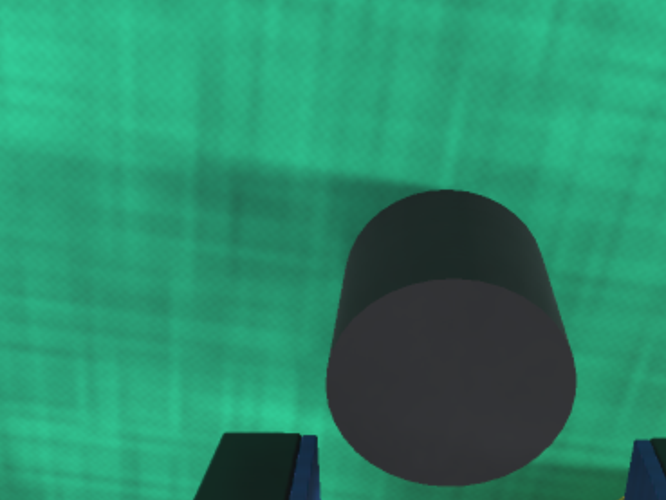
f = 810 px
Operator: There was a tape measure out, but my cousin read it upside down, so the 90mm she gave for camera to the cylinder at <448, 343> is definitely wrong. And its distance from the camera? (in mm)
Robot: 80mm
